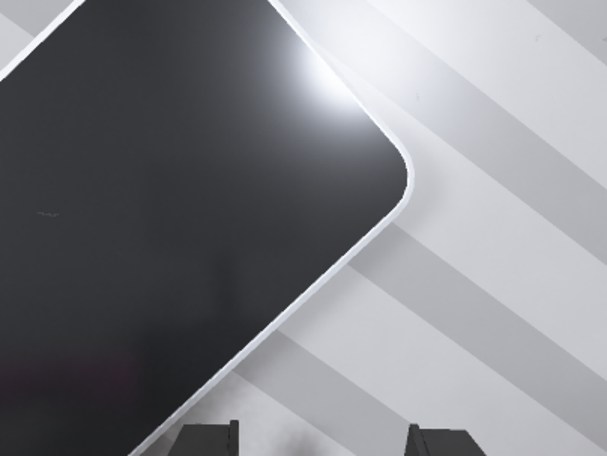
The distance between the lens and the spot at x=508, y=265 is 14cm.
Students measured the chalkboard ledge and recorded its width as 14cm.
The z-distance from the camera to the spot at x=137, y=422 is 13cm.
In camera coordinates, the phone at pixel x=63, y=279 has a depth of 12cm.
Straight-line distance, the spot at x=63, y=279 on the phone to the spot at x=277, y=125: 5cm.
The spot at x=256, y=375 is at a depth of 14cm.
